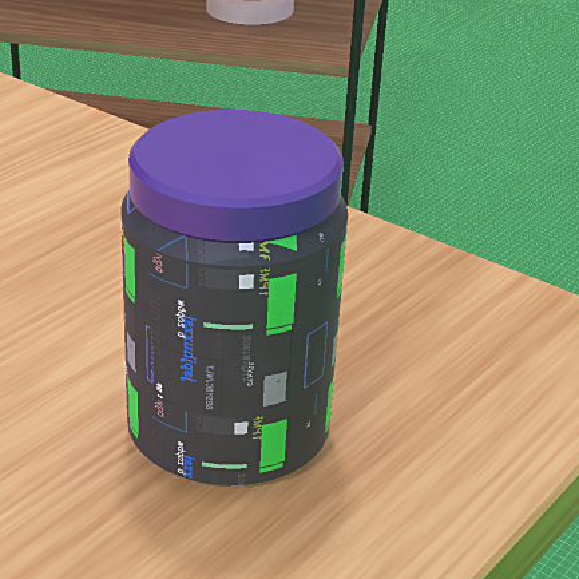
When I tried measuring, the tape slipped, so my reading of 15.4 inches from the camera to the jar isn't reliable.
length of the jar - 4.9 inches
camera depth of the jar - 14.3 inches
